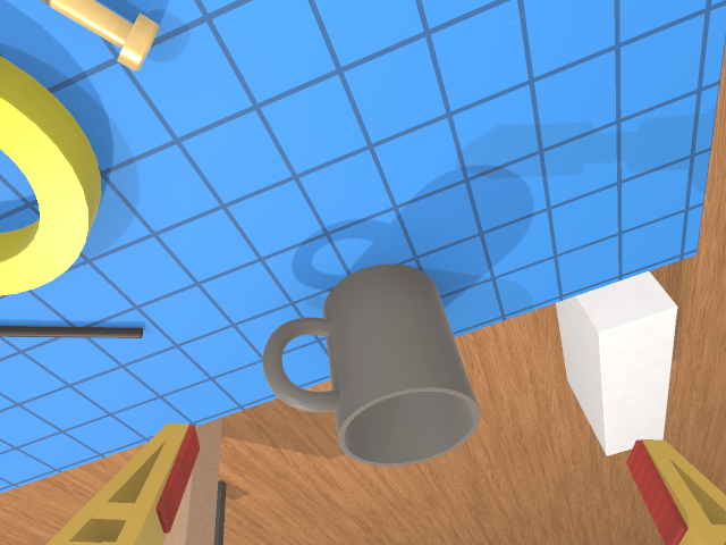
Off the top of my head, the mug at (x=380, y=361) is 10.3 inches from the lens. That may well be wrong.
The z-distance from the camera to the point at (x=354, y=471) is 90.4 inches.
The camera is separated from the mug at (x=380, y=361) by 9.7 inches.
